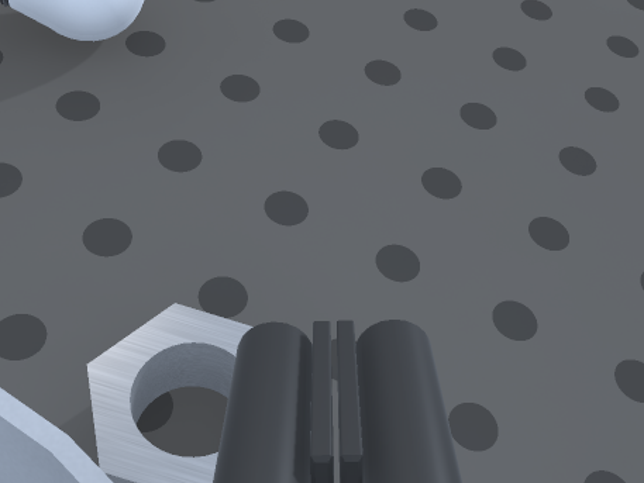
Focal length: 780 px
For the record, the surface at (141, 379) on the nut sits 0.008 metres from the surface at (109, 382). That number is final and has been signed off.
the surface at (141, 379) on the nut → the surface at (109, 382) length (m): 0.008
